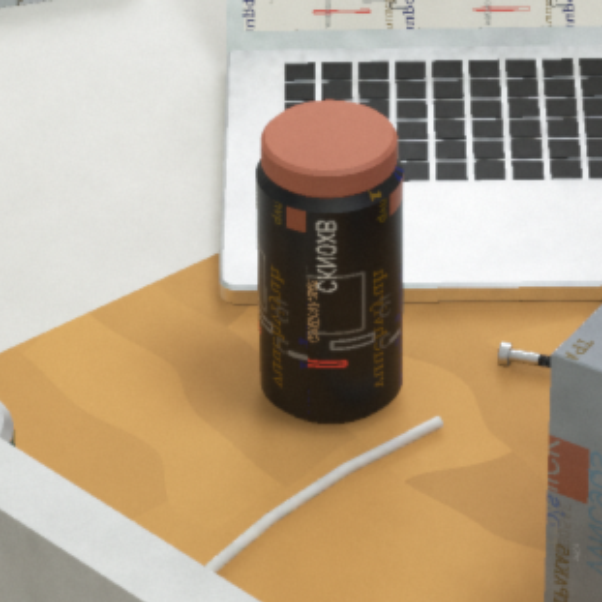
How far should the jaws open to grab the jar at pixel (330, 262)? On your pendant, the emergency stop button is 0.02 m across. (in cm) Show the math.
Distance ≈ 197.3 cm
Endpoints: (258, 262), (401, 262)
Size in pixels = 401 - 258 = 143 px
Focal length ≈ 4310 px
Physical size = distance * size in pixels / focal length = 197.3 * 143 / 4310 = 6.5 cm
